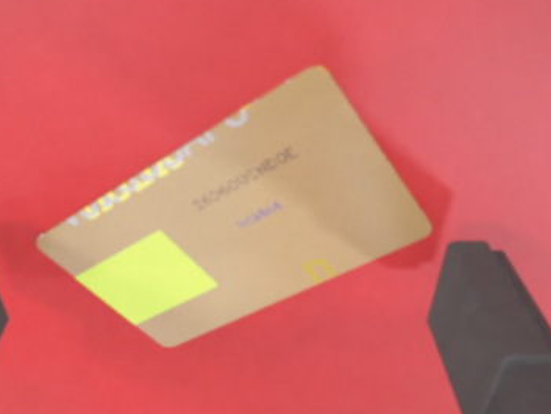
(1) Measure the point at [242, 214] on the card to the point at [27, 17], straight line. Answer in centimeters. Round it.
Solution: 6 cm
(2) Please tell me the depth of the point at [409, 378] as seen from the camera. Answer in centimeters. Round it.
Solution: 17 cm
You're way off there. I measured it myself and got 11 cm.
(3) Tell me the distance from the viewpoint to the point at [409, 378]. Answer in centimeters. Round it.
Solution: 11 cm
